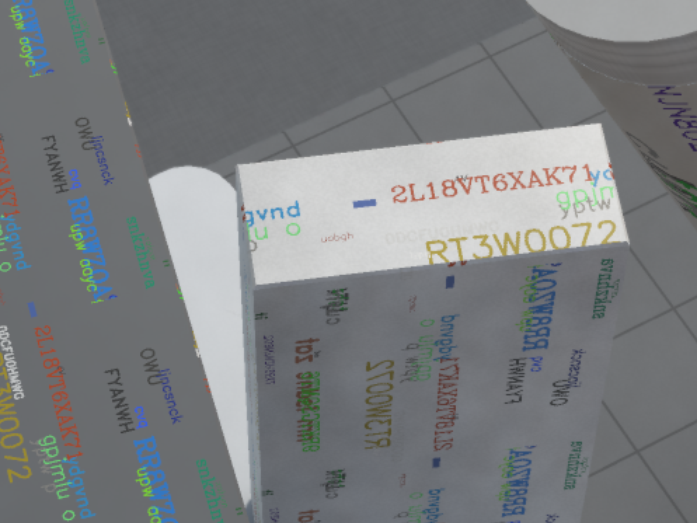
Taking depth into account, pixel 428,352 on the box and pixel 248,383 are 0.071 meters apart.
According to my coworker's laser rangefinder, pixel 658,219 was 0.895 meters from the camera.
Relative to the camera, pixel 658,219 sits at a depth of 0.895 meters.
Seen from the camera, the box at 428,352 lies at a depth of 0.702 meters.
